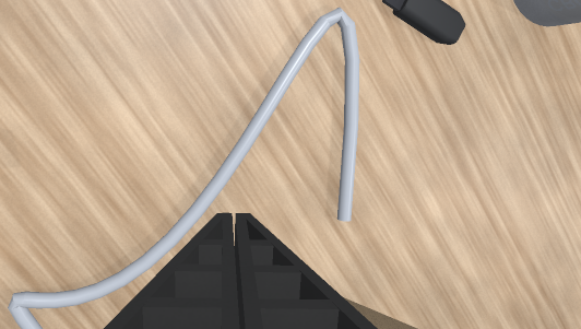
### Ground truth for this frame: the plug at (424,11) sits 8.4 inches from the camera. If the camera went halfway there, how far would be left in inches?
4.2 inches

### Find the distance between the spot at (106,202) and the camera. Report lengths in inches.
roughly 7.2 inches

